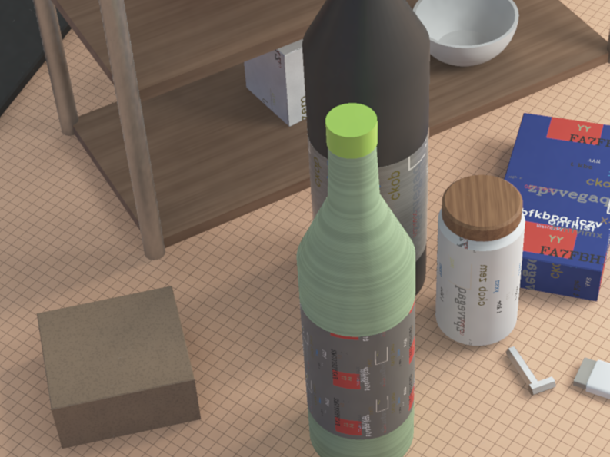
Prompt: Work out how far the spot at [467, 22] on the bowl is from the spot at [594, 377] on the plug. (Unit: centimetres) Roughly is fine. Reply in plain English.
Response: 42 centimeters

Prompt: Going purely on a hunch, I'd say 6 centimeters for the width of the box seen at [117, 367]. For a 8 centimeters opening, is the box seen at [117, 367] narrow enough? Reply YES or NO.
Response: NO

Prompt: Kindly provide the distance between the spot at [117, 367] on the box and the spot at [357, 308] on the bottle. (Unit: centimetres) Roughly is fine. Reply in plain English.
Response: About 23 centimeters, straight-line.

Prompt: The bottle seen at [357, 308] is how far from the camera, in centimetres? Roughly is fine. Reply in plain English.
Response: Approximately 94 centimeters.

